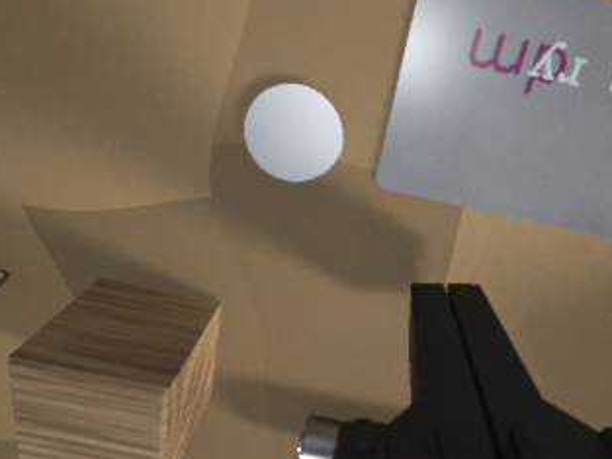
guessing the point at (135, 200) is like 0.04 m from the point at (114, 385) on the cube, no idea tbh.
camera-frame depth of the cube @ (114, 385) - 0.11 m
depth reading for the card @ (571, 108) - 0.1 m
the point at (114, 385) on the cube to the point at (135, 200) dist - 0.05 m
